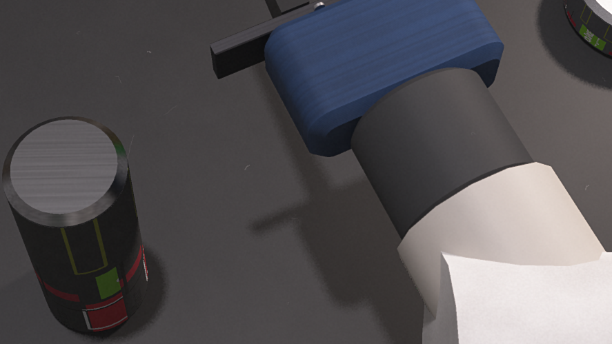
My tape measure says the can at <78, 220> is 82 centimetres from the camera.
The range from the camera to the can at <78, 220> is 82 centimetres.
